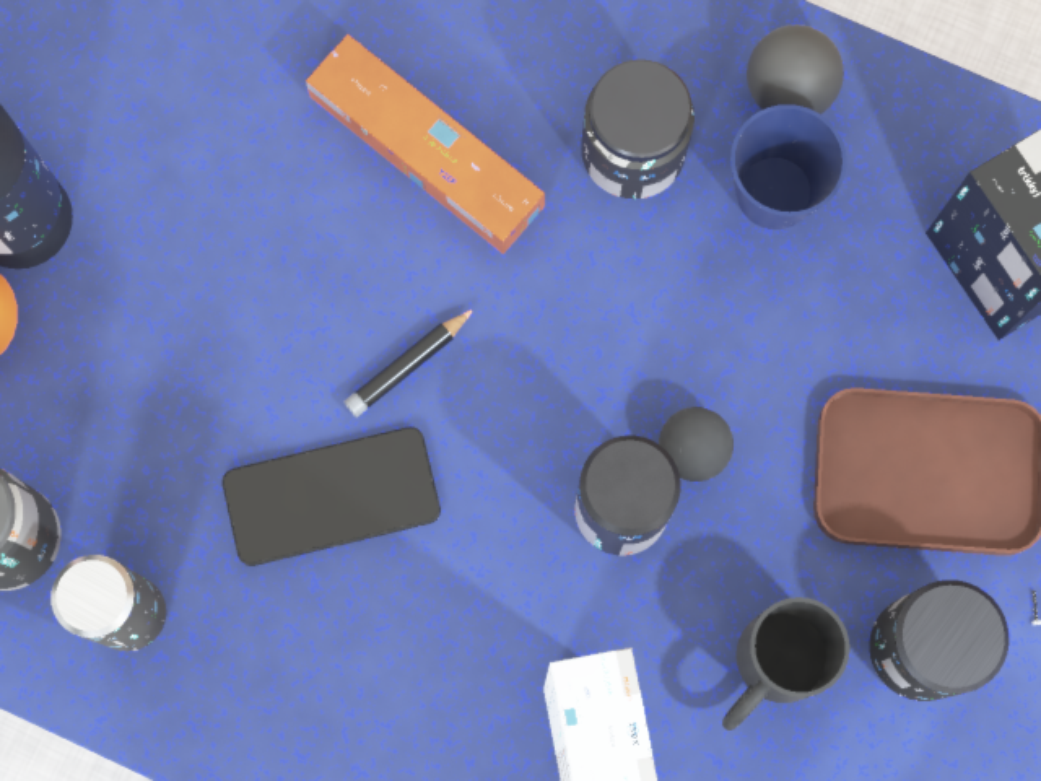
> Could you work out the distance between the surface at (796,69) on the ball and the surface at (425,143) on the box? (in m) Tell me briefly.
Roughly 0.27 meters.
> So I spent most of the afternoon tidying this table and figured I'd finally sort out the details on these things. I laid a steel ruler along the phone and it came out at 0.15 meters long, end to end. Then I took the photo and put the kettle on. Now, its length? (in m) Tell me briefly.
From what you told me, 0.15 meters.
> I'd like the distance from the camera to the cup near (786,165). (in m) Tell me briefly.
1.55 meters from the camera.
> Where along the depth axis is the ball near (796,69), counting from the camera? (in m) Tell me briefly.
That's 1.5 meters.
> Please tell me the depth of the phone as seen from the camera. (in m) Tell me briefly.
It's 1.5 meters away.
